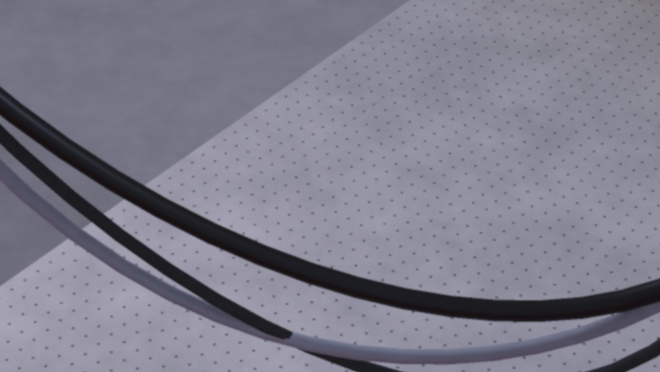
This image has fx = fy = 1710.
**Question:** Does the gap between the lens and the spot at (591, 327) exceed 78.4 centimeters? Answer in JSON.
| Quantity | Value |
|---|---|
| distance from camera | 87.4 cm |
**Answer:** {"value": true}

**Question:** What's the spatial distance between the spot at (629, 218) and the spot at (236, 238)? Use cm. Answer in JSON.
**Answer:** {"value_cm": 66.8}

